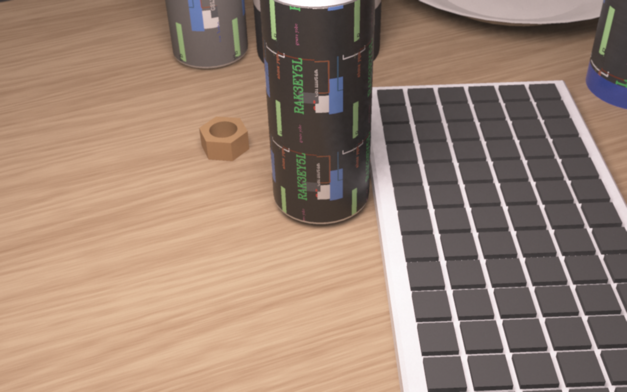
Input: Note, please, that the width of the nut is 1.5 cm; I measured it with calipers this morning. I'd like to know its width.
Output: 1.5 cm
